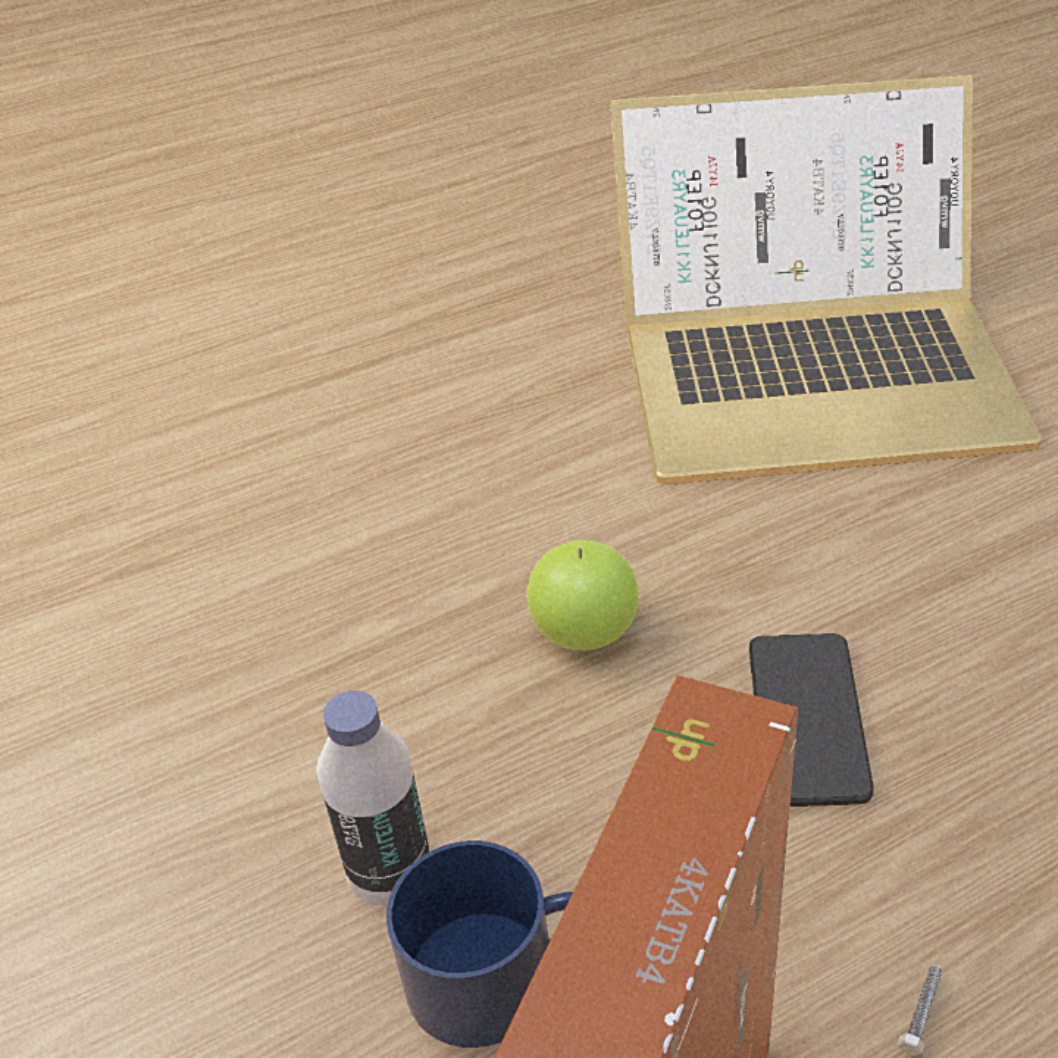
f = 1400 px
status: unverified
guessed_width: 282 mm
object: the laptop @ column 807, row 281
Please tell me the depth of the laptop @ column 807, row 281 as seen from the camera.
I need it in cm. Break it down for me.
Physical size ≈ 33.0 cm
Opposite edges: (625, 293), (970, 261)
Size in pixels = √((970 - 625)² + (293 - 261)²) = 346 px
Distance = focal length × physical size / size in pixels = 1400 × 33.0 / 346 = 133.5 cm
